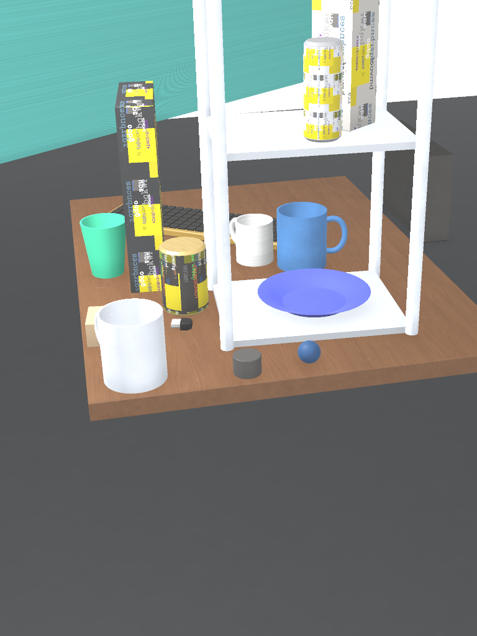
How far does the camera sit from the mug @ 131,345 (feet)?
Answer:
4
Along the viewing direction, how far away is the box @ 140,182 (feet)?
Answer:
4.8
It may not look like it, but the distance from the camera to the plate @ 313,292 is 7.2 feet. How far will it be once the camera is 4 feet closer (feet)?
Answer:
3.2
